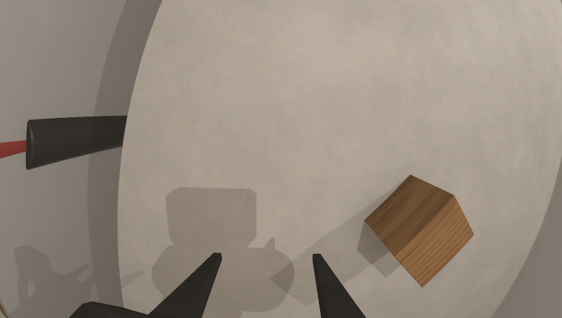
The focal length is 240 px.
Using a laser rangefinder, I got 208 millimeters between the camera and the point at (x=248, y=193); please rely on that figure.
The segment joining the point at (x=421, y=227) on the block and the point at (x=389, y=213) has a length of 44 millimeters.
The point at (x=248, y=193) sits 208 millimeters from the camera.
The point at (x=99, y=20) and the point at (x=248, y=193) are 348 millimeters apart.
